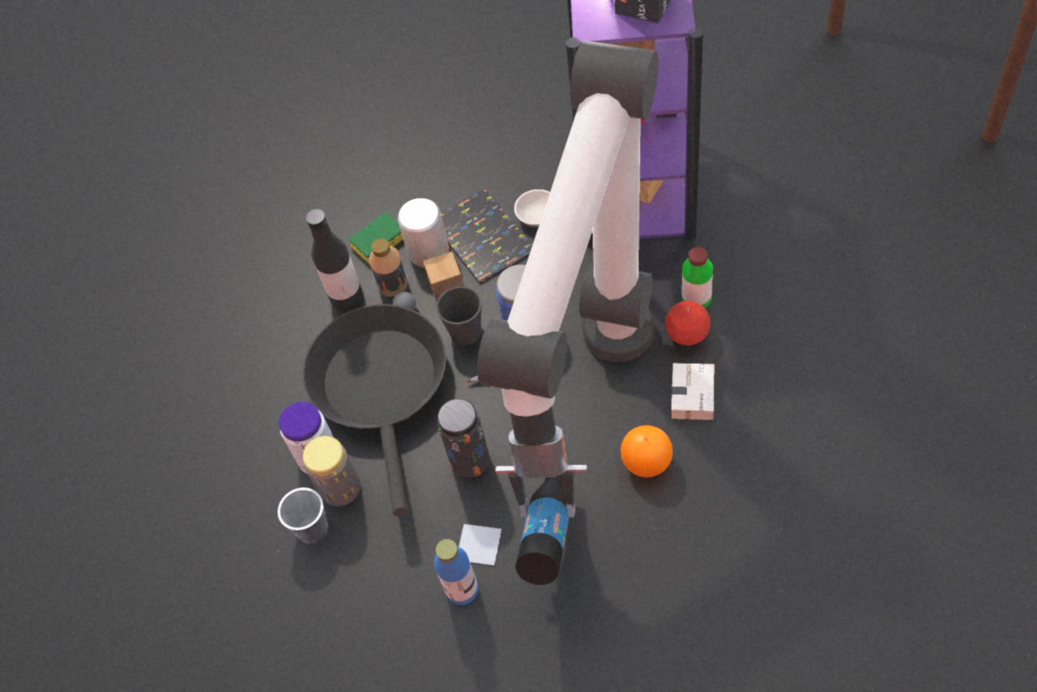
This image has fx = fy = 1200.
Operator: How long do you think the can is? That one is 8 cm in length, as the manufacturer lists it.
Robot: 8 cm
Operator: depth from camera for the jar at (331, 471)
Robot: roughly 138 cm
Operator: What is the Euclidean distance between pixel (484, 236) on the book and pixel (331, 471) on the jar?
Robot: roughly 43 cm
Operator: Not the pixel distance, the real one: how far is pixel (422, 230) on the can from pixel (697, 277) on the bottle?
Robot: roughly 36 cm
